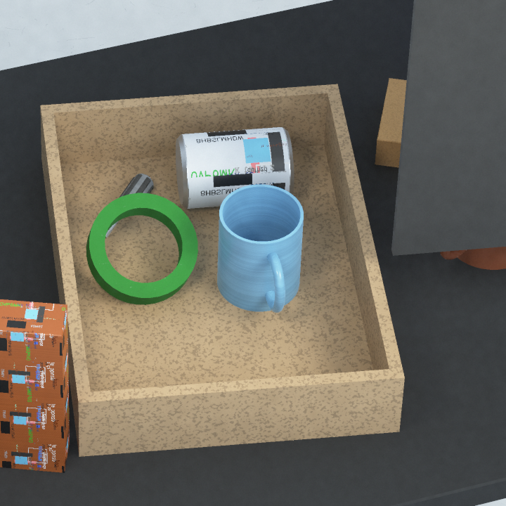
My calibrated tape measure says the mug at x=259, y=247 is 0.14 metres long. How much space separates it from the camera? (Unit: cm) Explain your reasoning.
Actual span = 14.0 cm (given)
Endpoints: (255, 311), (263, 184)
Span in the image = sqrt((263 - 255)^2 + (311 - 184)^2) = 127 px
Focal length ≈ 3120 px
Distance = focal length * actual span / span in the image = 3120 * 14.0 / 127 = 343.9 cm
